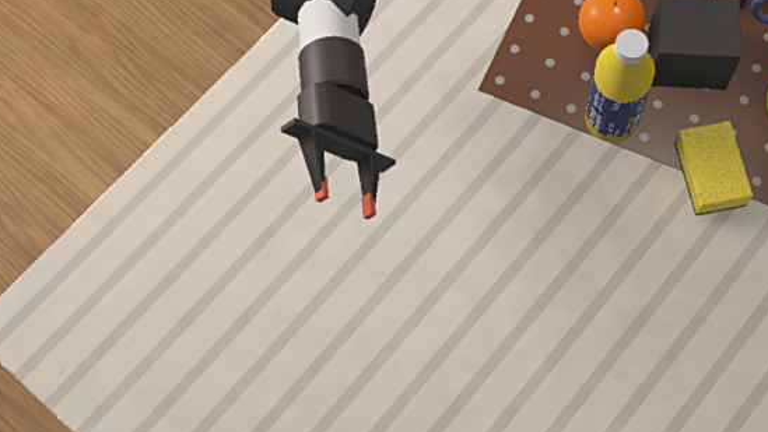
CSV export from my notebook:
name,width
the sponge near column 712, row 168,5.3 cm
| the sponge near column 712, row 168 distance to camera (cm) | 101.2 |
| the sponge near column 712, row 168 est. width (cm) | 5.3 |
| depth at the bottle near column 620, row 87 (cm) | 94.7 |
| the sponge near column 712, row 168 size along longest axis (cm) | 8.2 |
